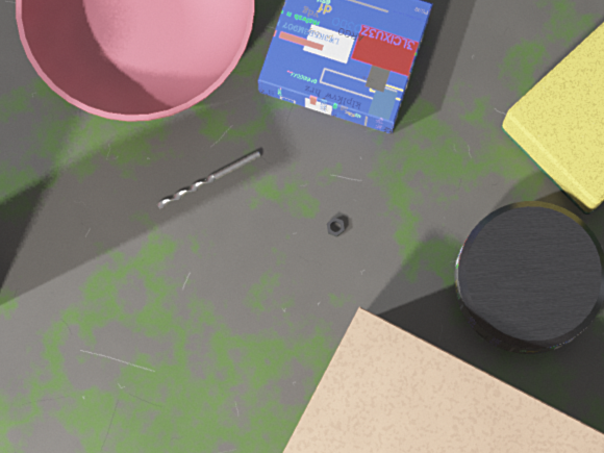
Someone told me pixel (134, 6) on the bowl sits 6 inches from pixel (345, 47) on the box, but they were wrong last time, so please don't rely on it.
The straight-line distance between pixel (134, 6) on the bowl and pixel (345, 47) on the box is 5 inches.
